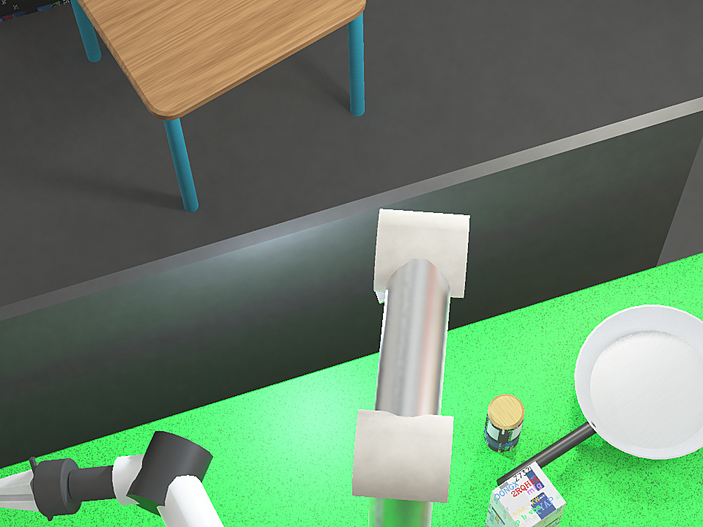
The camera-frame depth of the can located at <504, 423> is 3 m.
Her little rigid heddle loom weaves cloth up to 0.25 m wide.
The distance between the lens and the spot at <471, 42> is 4.1 m.
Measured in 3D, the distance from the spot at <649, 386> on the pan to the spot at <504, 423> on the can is 0.3 m.
